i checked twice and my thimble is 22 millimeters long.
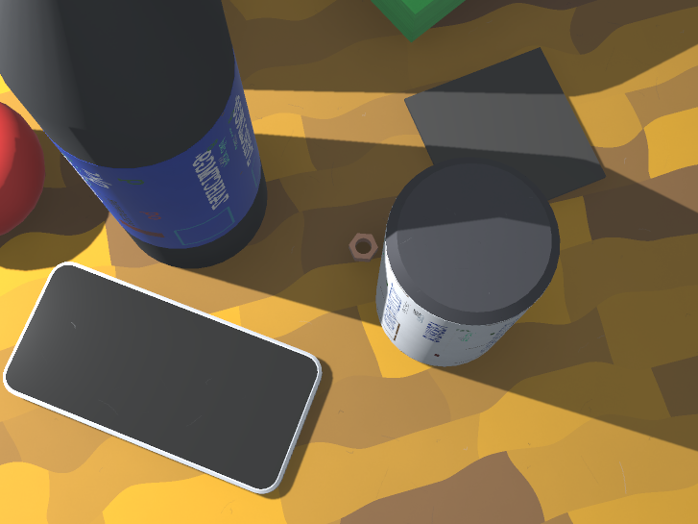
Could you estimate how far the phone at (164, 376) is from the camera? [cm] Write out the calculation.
Actual span ≈ 14.5 cm
Opposite edges: (26, 323), (301, 430)
Span in the image = √((301 - 26)² + (430 - 323)²) = 295 px
Focal length ≈ 940 px
Distance from the camera = focal length × actual span / span in the image = 940 × 14.5 / 295 = 46.2 cm
